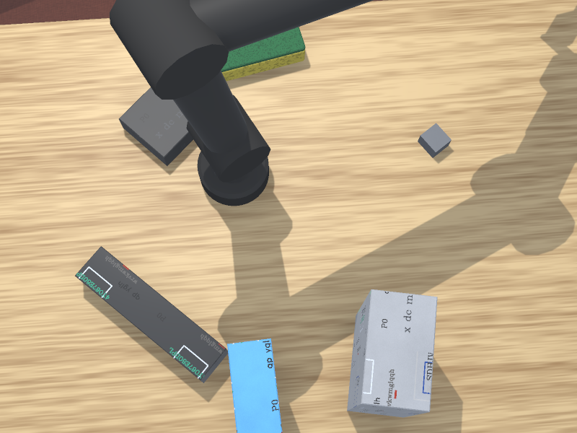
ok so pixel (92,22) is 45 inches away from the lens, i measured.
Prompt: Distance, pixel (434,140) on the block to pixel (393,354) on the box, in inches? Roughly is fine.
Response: ~14 inches

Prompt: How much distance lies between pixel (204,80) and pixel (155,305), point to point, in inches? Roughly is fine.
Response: ~15 inches

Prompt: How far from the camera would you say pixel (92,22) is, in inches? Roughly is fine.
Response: 45 inches

